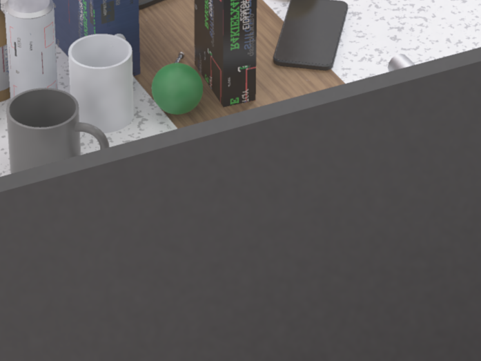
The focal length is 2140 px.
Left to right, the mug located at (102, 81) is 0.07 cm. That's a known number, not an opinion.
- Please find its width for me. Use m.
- I think there's been a mix-up: it looks like 0.07 m, not 0.07 cm.
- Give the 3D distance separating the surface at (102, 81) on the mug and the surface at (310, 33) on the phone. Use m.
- Approximately 0.3 m.
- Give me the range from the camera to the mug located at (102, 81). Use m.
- Somewhere near 2.31 m.
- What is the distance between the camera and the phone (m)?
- The depth is 2.49 m.
